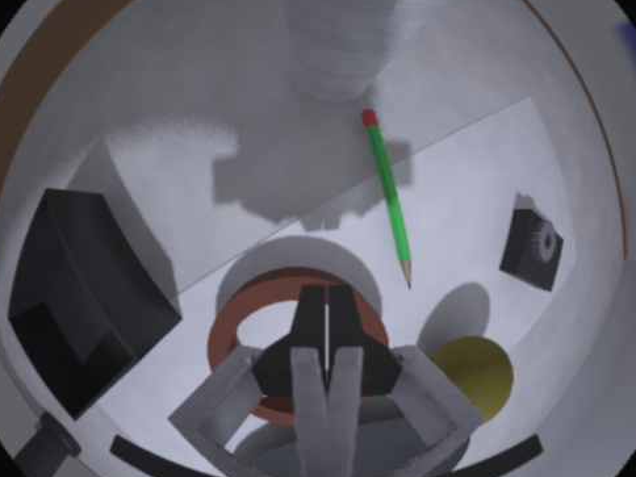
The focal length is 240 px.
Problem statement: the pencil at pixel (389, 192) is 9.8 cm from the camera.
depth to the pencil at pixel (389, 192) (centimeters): 9.8
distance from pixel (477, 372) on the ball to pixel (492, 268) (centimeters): 6.8
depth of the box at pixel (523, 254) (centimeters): 9.9
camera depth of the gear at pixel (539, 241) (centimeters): 9.3
